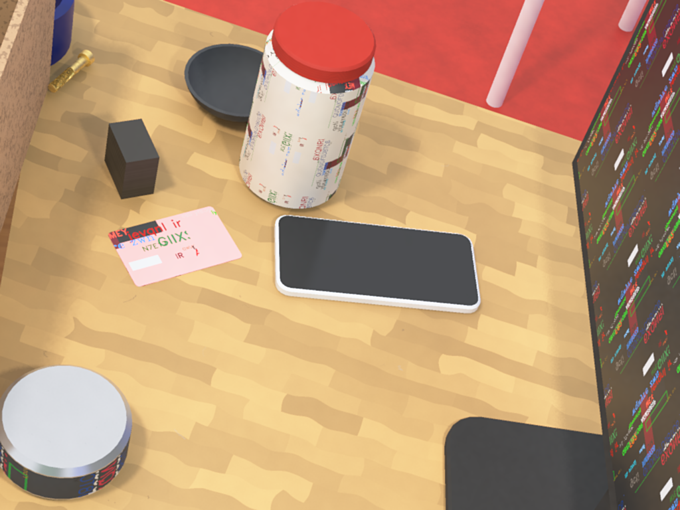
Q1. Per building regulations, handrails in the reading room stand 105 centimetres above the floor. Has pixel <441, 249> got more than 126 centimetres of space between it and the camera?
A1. no

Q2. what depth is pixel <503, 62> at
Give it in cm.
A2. approximately 233 centimetres

